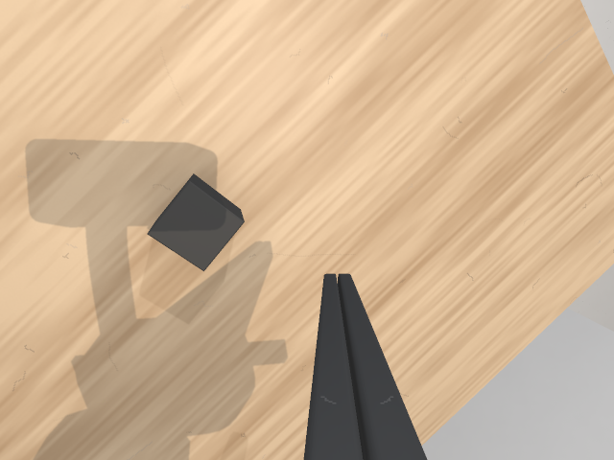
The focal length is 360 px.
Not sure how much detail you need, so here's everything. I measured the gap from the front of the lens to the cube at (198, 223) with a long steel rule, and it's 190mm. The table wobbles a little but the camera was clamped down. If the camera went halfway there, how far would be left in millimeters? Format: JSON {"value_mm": 95}
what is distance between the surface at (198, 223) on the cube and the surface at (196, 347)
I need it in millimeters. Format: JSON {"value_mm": 101}
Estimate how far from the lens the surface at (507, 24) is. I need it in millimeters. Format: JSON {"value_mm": 238}
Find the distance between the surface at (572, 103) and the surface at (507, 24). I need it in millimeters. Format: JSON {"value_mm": 80}
